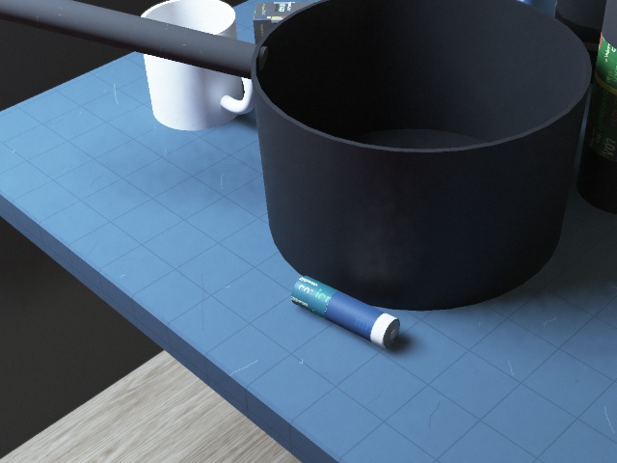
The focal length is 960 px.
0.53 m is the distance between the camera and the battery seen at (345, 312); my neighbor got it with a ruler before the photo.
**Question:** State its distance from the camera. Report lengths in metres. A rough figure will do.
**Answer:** 0.53 m

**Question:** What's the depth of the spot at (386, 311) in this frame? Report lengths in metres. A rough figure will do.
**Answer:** about 0.55 m

